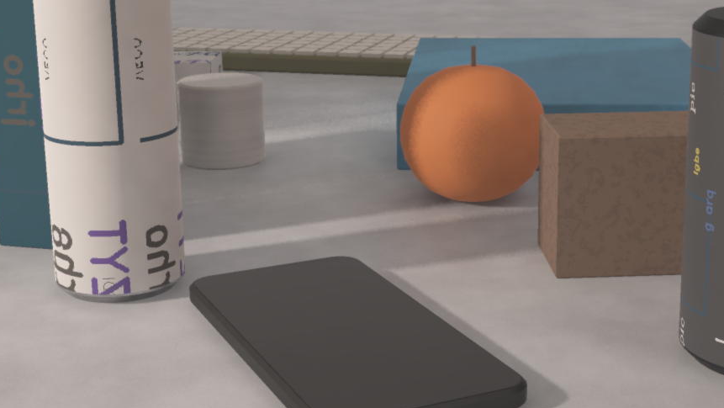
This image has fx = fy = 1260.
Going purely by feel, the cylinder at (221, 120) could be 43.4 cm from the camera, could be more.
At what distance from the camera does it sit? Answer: 71.4 cm
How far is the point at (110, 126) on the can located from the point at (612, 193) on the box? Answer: 20.5 cm
